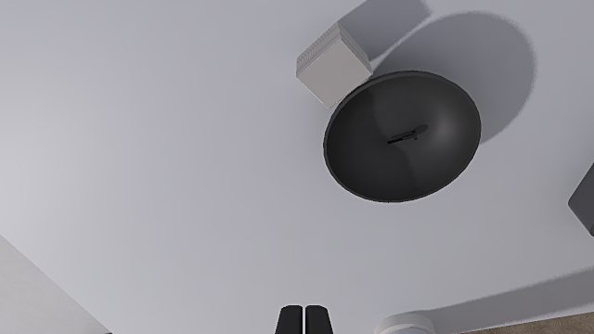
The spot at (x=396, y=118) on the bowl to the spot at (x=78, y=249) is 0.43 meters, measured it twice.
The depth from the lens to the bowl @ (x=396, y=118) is 0.388 meters.
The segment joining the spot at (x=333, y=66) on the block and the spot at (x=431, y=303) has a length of 0.413 meters.
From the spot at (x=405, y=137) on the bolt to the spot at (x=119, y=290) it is 0.45 meters.
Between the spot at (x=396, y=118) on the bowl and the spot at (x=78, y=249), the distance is 0.43 meters.
